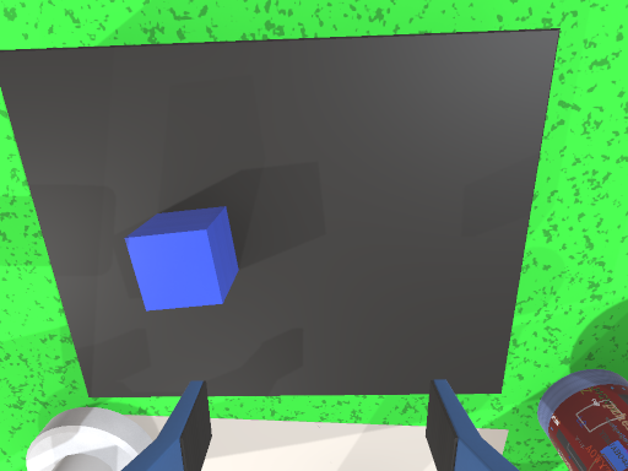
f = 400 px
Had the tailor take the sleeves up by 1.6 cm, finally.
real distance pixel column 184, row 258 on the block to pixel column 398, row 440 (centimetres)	24
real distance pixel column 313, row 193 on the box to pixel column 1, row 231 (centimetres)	21
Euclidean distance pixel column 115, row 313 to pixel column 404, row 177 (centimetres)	15
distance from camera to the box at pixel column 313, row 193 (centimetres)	17
